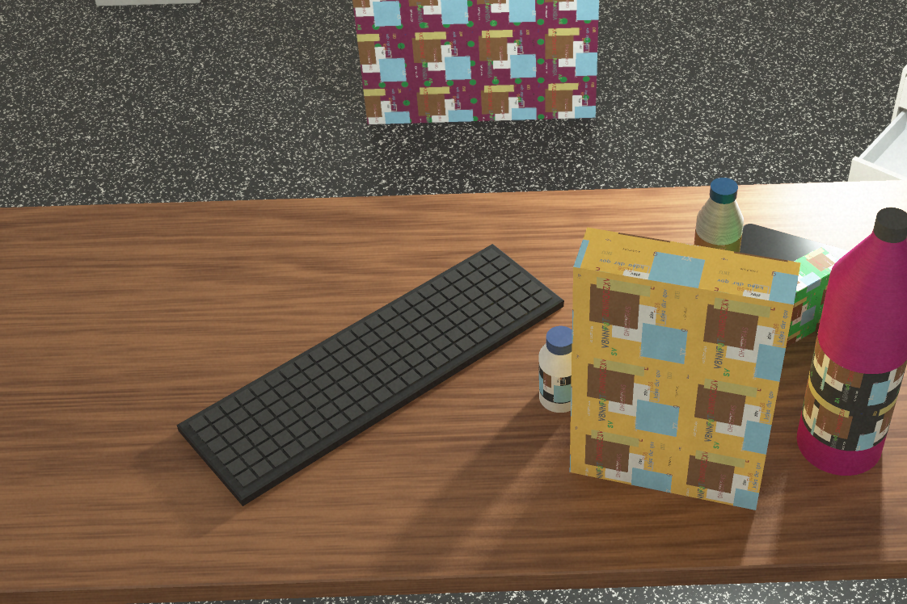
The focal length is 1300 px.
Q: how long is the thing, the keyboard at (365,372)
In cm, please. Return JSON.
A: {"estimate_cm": 43.3}
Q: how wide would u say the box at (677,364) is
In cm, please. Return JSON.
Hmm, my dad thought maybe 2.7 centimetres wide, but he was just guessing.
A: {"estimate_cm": 19}
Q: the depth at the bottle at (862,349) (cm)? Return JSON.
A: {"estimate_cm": 120.3}
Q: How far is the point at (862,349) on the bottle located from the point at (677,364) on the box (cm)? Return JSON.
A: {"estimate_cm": 17.5}
